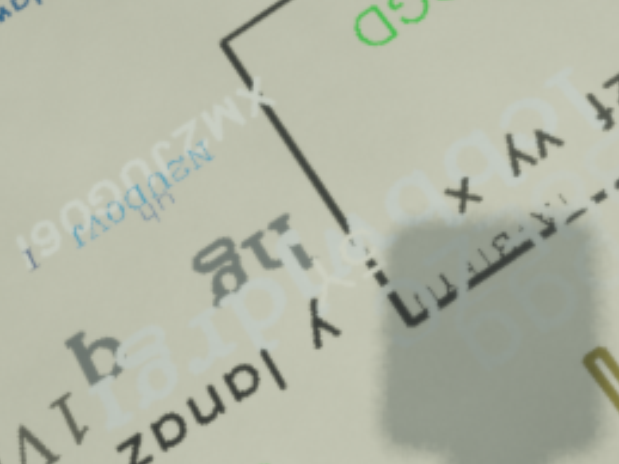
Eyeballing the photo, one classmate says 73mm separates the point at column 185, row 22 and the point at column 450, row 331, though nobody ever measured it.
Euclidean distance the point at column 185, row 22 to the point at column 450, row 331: 84mm
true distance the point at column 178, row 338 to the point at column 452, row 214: 51mm
